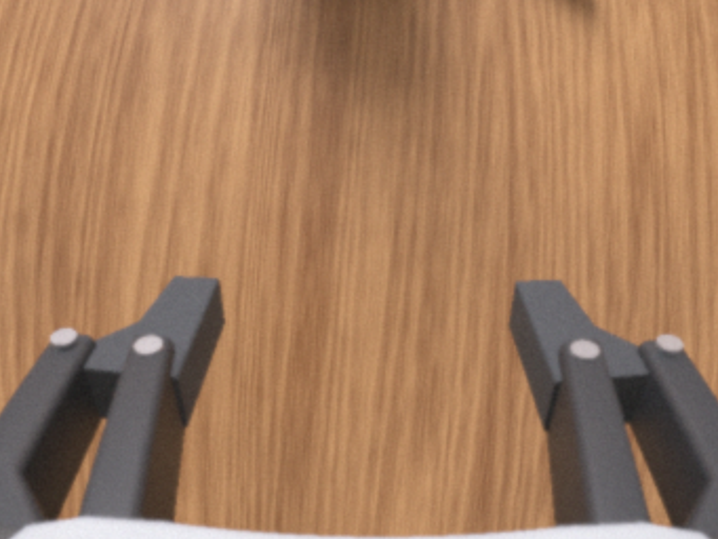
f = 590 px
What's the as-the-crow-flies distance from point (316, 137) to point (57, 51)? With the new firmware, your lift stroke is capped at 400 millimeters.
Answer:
88 millimeters
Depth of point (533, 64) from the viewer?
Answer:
167 millimeters
